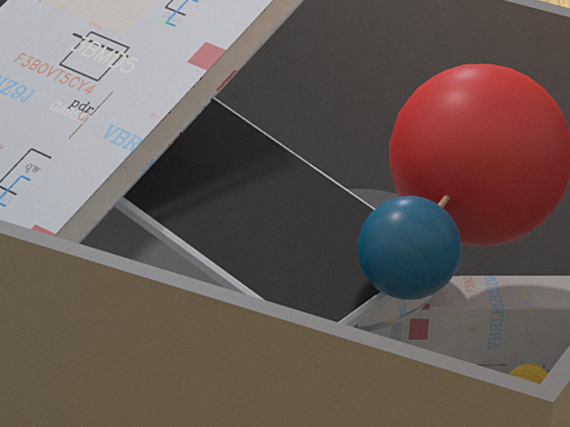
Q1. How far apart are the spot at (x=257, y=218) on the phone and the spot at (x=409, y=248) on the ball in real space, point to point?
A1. ~3.4 inches

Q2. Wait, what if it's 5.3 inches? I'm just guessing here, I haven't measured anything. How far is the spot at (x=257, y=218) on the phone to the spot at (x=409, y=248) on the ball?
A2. ~3.4 inches

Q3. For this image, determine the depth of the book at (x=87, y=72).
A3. ~51.4 inches

